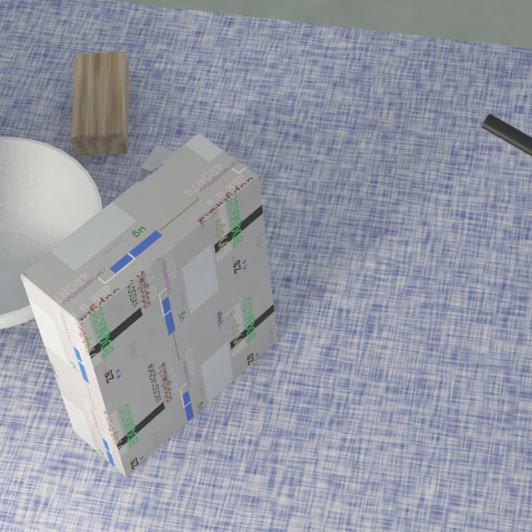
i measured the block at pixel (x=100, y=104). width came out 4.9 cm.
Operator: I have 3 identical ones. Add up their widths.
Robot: 14.7 cm
